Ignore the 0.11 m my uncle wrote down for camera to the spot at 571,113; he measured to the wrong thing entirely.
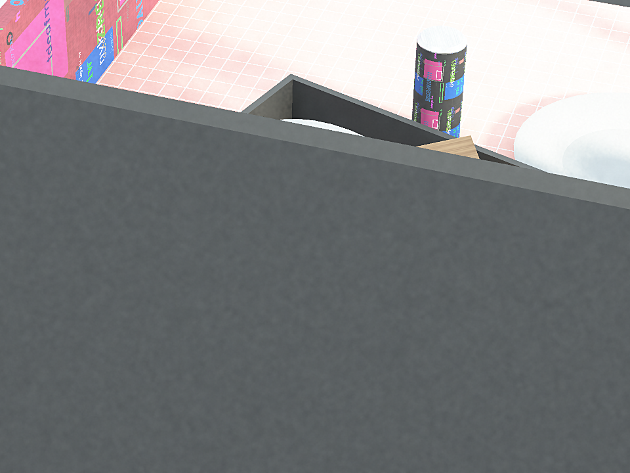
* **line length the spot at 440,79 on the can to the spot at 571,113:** 0.19 m
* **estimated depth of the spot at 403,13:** 2.28 m
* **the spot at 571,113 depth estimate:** 2.09 m
